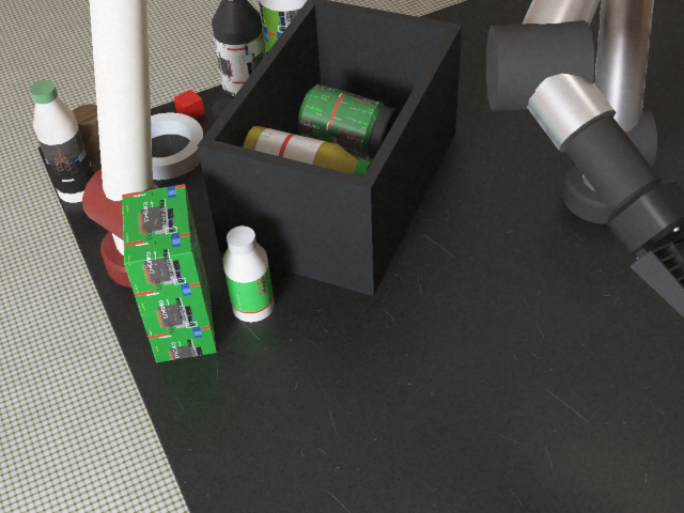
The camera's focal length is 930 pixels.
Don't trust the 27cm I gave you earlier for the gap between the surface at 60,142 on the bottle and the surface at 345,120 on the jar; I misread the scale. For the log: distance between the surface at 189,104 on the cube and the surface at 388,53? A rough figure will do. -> 29cm.
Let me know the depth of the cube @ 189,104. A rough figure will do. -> 127cm.
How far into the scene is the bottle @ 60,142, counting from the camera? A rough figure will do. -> 111cm.
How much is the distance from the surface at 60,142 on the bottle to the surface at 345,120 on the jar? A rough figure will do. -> 35cm.
